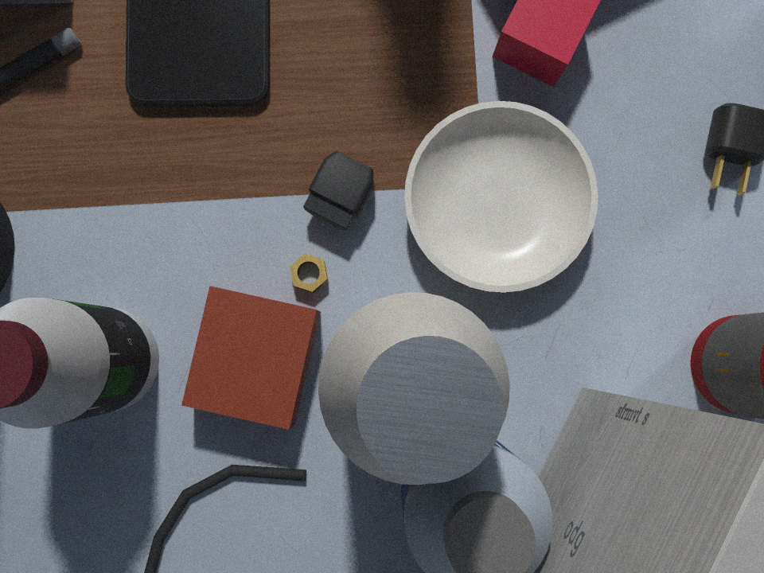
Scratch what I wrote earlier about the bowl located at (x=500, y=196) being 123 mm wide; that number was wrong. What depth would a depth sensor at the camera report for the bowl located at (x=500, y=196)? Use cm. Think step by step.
Real size ~ 8.8 cm
Edge pixels: (433, 128), (569, 264)
Size in pixels = sqrt((569 - 433)**2 + (264 - 128)**2) = 192 px
Focal length ~ 850 px
Distance = focal length * real size / size in pixels = 850 * 8.8 / 192 = 39.0 cm
